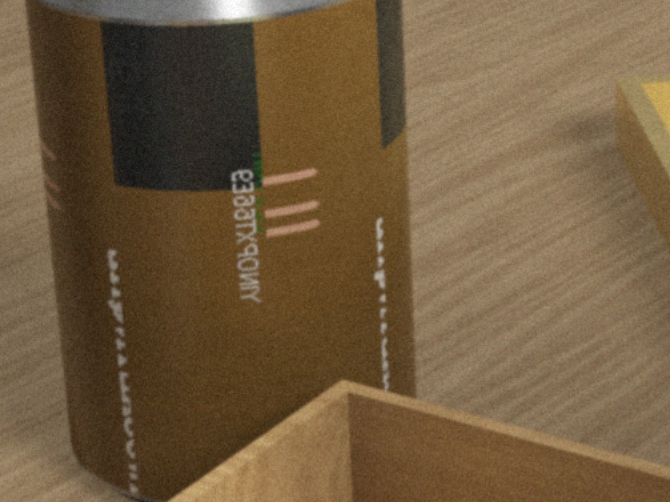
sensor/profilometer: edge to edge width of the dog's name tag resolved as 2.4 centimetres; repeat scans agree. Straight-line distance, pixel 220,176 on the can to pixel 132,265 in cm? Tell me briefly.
~2.7 centimetres

